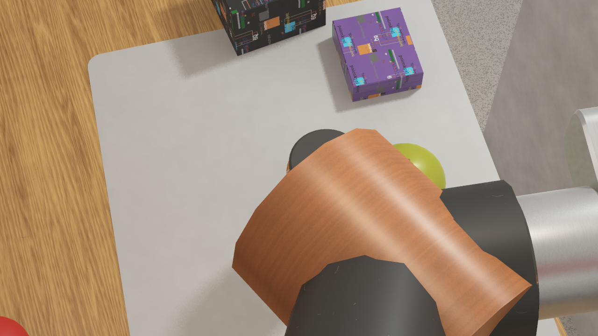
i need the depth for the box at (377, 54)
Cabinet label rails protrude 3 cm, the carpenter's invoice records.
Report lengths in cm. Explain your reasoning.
Actual span ≈ 7.5 cm
Endpoints: (340, 61), (414, 46)
Span in the image = sqrt((414 - 340)^2 + (61 - 46)^2) = 76 px
Focal length ≈ 940 px
Depth = focal length * actual span / span in the image = 940 * 7.5 / 76 = 92.8 cm
